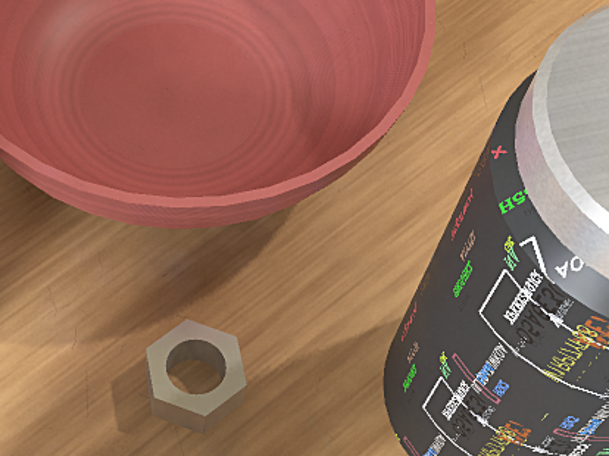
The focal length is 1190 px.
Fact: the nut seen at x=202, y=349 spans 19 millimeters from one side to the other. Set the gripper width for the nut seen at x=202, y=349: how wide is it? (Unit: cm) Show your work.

True size ≈ 1.9 cm (given)
No estimate is needed, so the answer is 1.9 cm.
